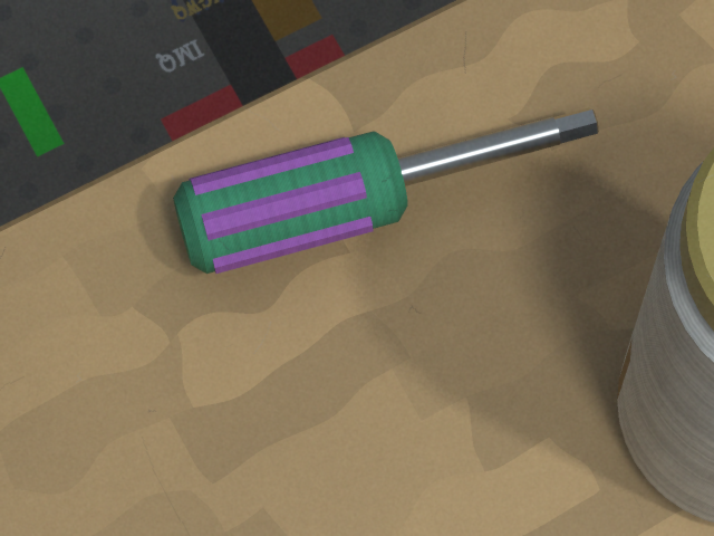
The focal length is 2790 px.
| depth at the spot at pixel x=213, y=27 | 164.5 centimeters |
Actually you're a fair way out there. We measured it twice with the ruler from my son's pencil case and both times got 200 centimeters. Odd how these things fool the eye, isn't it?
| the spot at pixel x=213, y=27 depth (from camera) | 200 centimeters |
